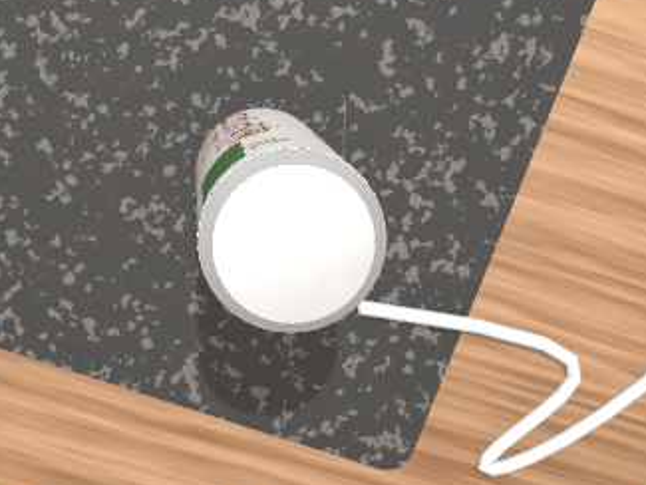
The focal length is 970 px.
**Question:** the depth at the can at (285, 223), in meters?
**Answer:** Around 0.266 metres.

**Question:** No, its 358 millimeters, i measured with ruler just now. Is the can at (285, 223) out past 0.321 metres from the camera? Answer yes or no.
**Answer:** Yes.

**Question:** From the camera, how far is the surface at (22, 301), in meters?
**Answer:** Around 0.533 metres.

